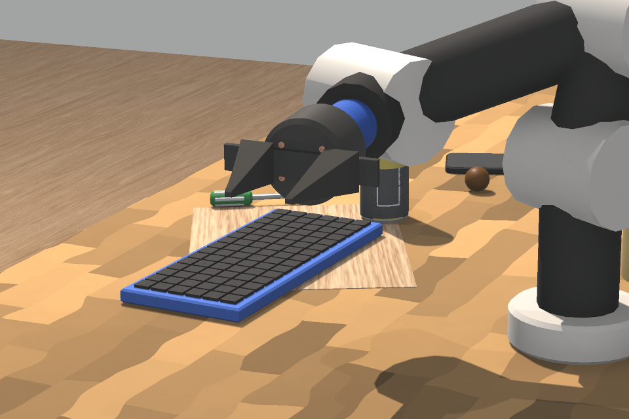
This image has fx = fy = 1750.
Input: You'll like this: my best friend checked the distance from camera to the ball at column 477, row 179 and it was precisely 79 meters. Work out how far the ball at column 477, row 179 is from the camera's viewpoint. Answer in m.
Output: Roughly 2 meters. The 79 meters figure must have the wrong number or unit.
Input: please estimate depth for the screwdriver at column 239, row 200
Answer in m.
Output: 1.96 meters.
